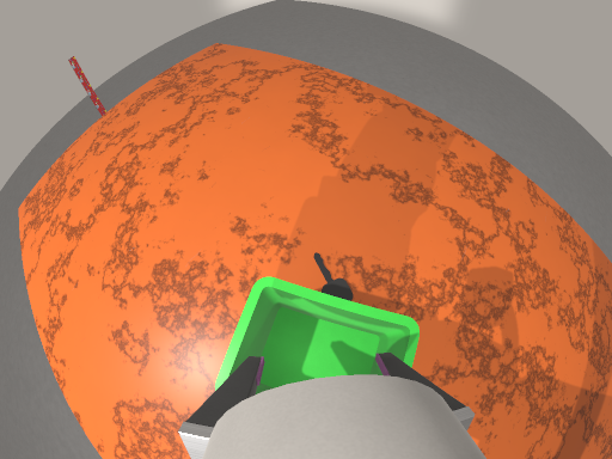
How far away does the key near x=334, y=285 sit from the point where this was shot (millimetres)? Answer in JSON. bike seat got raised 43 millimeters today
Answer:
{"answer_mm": 215}
